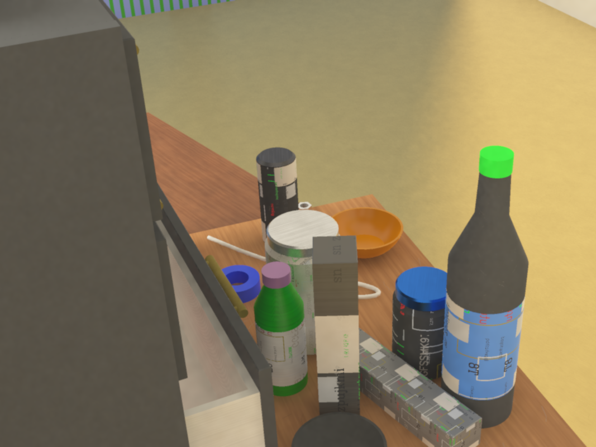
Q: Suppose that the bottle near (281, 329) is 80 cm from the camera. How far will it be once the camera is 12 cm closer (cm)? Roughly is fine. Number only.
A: 68
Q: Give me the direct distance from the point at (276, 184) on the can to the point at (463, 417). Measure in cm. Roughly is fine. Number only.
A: 38
